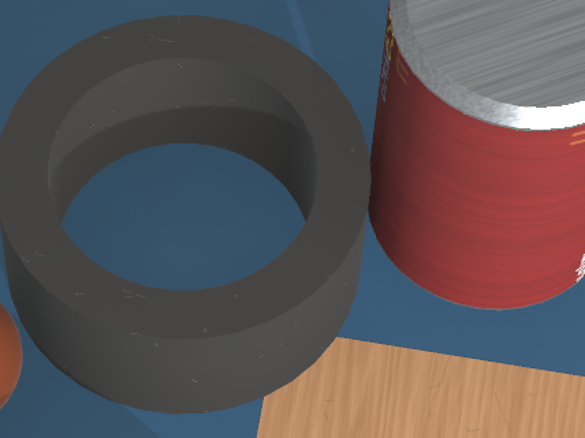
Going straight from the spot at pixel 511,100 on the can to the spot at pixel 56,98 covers 14 centimetres.
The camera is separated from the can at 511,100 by 63 centimetres.
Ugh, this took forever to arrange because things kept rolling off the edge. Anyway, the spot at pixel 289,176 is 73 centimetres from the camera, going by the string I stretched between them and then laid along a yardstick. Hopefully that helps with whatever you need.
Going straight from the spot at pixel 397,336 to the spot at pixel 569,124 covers 11 centimetres.
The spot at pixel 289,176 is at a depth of 73 centimetres.
